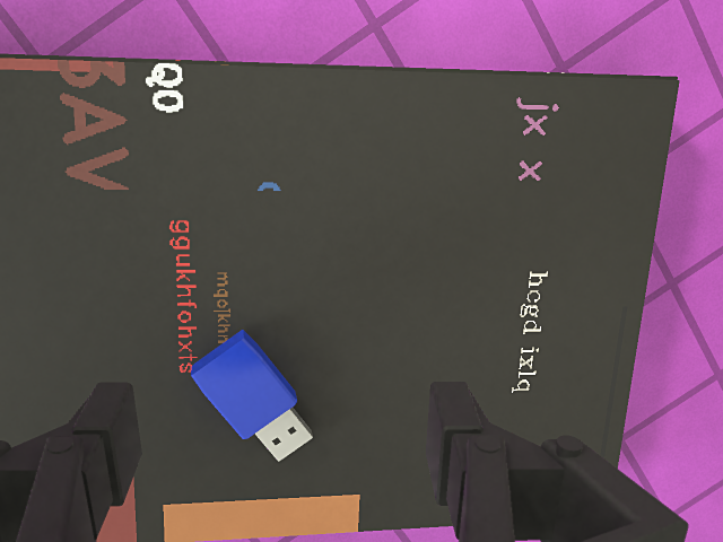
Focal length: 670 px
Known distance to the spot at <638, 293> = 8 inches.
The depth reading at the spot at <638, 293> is 8 inches.
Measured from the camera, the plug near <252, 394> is 7 inches away.
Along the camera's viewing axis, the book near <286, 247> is 7 inches out.
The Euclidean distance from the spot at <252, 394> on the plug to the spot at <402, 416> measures 2 inches.
